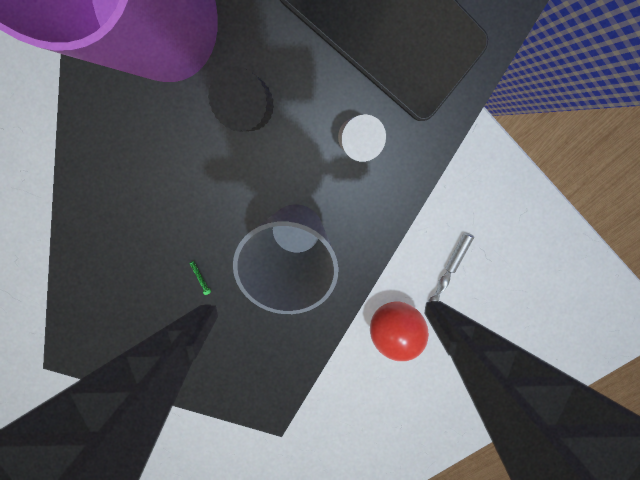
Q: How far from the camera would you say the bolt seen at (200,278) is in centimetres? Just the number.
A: 27.4
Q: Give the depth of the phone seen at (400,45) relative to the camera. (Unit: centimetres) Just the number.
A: 19.4
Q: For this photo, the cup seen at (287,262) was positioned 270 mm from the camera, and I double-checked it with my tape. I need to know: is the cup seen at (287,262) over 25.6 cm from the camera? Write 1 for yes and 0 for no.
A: 1
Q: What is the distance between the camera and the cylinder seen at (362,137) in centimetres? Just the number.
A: 19.8
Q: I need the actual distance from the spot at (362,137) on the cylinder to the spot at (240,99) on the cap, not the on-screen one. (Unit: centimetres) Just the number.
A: 9.9
